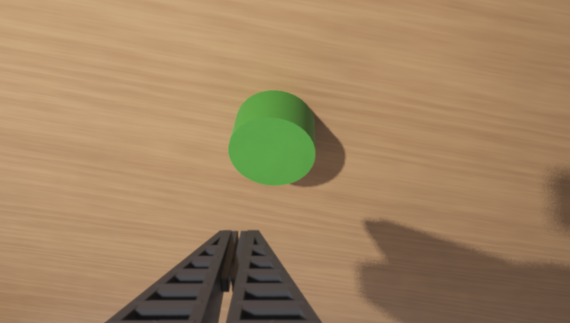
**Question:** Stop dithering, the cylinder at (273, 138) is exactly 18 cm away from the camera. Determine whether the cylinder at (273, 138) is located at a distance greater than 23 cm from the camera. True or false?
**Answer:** False.

